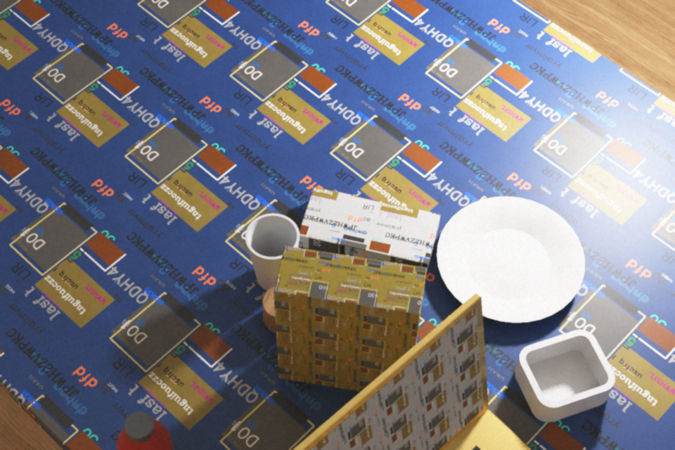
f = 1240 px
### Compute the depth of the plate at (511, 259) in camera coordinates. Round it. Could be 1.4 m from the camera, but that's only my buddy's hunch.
1.6 m

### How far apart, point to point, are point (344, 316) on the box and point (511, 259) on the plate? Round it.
0.3 m

